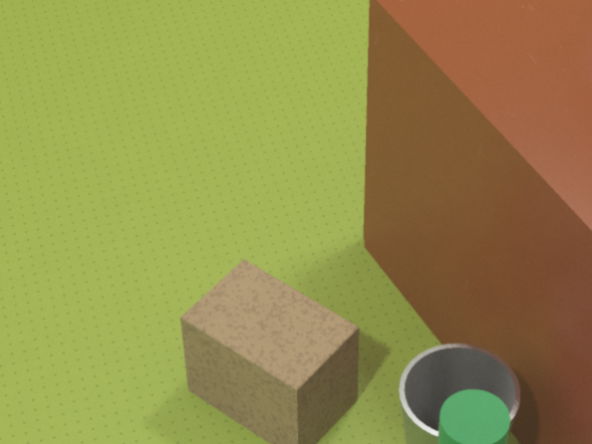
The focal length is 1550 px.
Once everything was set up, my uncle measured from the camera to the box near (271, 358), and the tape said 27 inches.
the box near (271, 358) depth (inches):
27
